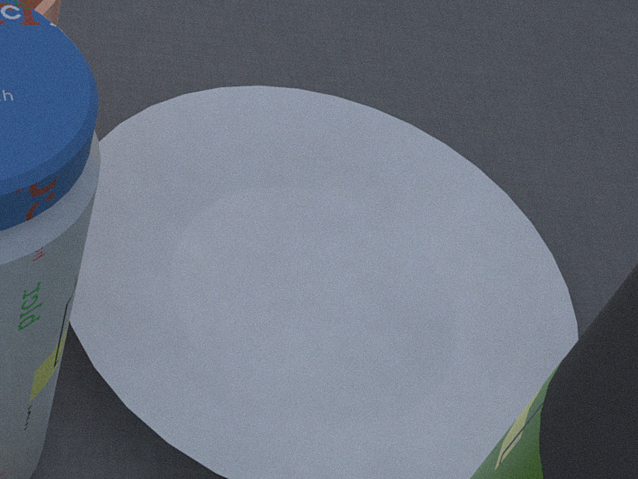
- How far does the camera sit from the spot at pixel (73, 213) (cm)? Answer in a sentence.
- Along the camera's viewing axis, the spot at pixel (73, 213) is 23.6 centimetres out.
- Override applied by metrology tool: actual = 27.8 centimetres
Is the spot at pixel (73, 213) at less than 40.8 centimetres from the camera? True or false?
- true
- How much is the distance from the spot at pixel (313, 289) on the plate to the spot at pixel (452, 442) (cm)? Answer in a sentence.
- The 3D distance between the spot at pixel (313, 289) on the plate and the spot at pixel (452, 442) comes to 9.4 centimetres.
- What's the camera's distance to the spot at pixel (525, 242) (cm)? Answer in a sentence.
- The camera depth at the spot at pixel (525, 242) is 51.7 centimetres.
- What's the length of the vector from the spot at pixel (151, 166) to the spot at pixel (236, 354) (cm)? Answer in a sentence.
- A straight line from the spot at pixel (151, 166) to the spot at pixel (236, 354) would be 10 centimetres long.
